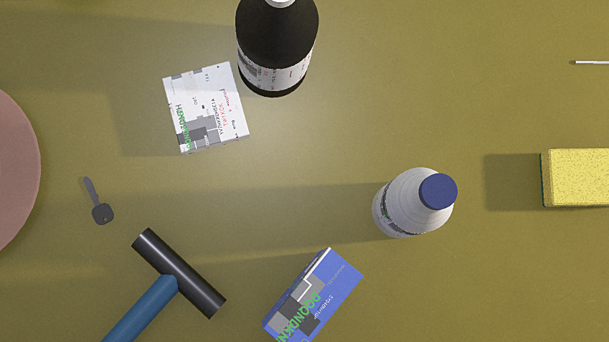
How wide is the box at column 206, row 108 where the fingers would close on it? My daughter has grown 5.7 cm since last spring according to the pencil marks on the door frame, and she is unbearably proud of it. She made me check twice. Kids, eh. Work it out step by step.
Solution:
Distance from the camera ≈ 106.2 cm
Endpoints: (172, 117), (239, 99)
Apparent span = √((239 - 172)² + (117 - 99)²) = 69 px
Focal length ≈ 1010 px
True span = distance from the camera × apparent span / focal length = 106.2 × 69 / 1010 = 7.3 cm
